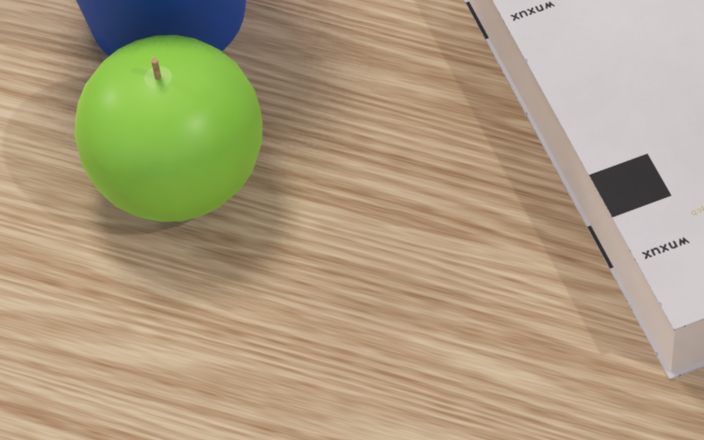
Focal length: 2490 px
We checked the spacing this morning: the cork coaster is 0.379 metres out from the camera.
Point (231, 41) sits 0.983 metres from the camera.
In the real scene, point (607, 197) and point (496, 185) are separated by 0.061 metres, point to point.
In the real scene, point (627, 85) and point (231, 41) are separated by 0.164 metres, point to point.
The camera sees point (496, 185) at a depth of 0.938 metres.
